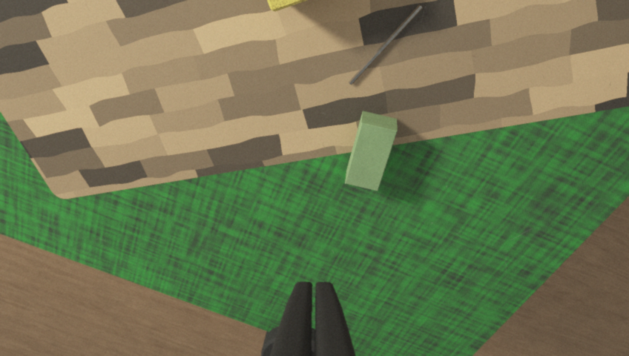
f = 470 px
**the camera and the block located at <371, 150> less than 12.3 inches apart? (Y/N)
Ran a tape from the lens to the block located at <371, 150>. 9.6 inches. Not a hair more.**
Y

